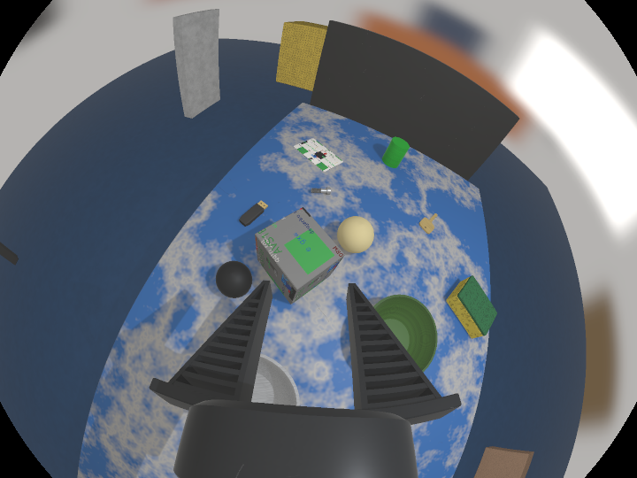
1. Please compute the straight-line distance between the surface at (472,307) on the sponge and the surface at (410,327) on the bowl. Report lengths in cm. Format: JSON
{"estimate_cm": 11}
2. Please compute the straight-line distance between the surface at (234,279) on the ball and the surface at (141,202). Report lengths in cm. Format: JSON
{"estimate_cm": 141.1}
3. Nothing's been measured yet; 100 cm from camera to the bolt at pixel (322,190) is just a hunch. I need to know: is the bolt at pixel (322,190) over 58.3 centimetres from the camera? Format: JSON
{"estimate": false}
